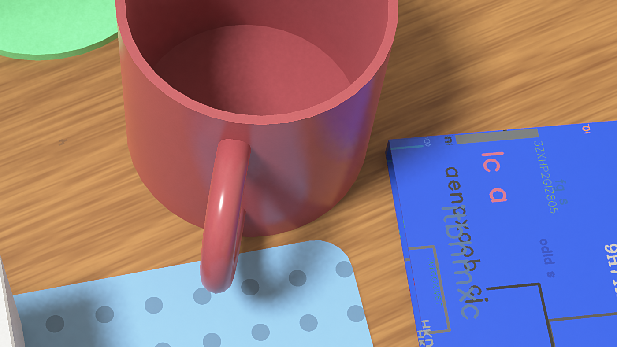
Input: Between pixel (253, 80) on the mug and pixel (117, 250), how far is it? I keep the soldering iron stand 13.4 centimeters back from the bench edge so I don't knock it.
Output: Roughly 8 centimeters.
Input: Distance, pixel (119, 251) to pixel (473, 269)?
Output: Roughly 11.9 centimeters.
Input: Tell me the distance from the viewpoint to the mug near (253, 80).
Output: Roughly 50 centimeters.
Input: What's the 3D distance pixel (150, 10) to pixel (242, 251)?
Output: Roughly 8.6 centimeters.
